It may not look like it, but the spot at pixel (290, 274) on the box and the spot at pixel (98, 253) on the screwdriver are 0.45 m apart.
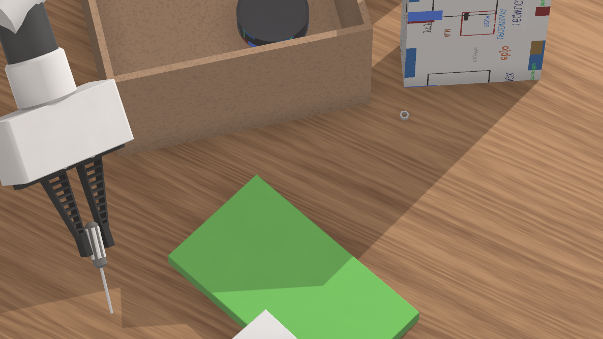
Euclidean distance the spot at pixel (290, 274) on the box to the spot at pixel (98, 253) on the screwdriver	0.45 m
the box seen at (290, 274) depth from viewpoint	3.44 m
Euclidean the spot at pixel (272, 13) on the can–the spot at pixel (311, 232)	0.3 m
